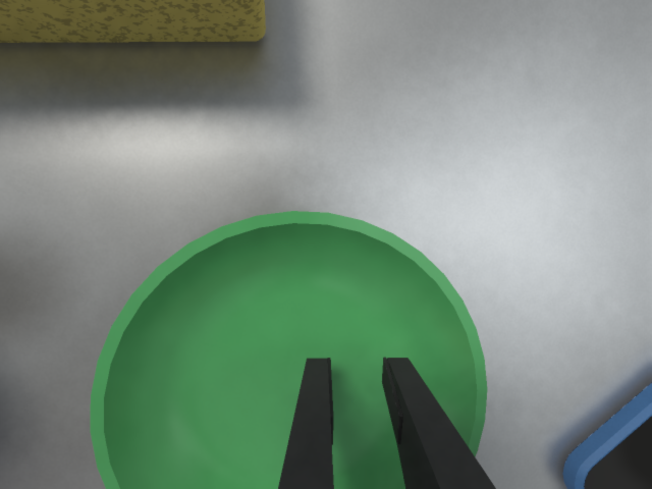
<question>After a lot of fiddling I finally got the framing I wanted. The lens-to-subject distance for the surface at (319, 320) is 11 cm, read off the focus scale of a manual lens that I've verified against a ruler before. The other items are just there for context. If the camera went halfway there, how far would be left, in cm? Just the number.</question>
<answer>5.5</answer>
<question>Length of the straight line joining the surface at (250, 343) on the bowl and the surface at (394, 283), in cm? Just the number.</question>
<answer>4.4</answer>
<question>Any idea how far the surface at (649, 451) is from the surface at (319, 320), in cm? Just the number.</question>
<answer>11.7</answer>
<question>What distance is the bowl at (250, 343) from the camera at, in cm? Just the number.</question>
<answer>10.8</answer>
